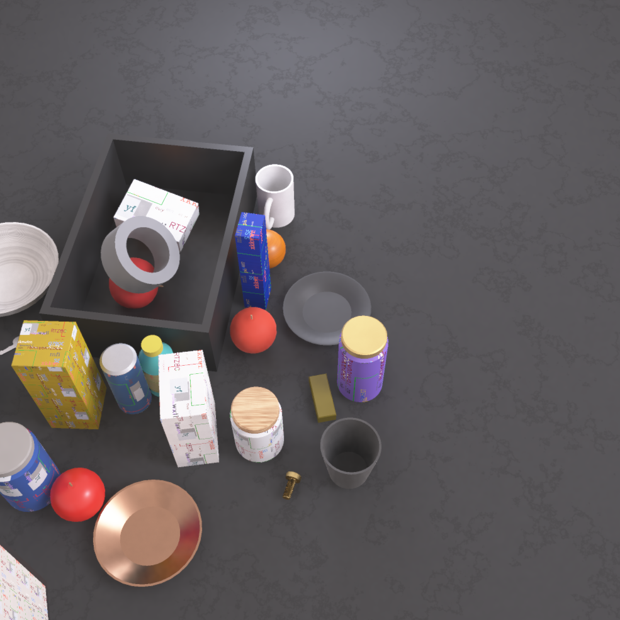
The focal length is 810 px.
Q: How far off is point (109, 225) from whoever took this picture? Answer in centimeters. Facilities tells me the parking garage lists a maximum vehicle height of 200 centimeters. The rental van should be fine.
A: approx. 144.4 cm
